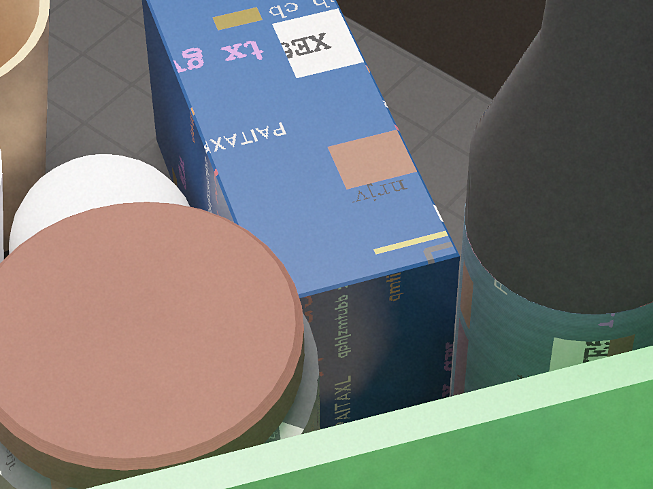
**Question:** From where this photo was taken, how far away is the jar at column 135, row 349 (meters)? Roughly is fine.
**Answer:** 0.48 m

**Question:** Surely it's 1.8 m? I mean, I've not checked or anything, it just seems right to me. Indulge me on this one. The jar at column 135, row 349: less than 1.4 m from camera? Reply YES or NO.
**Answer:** YES

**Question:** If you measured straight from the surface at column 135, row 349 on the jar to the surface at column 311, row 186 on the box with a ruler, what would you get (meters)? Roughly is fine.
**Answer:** 0.1 m

